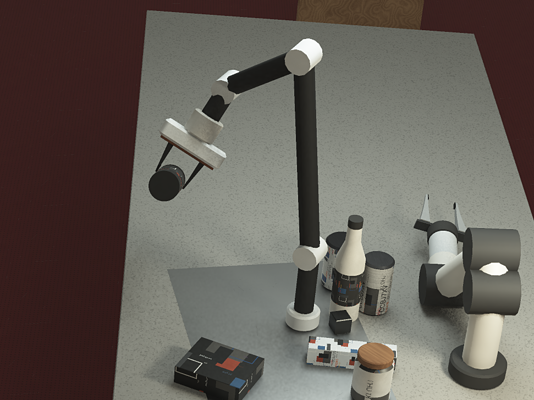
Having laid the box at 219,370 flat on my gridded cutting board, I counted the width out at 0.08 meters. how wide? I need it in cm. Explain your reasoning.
Real size ≈ 8.0 cm (your figure)
There's nothing to calculate: the width is 8.0 cm.
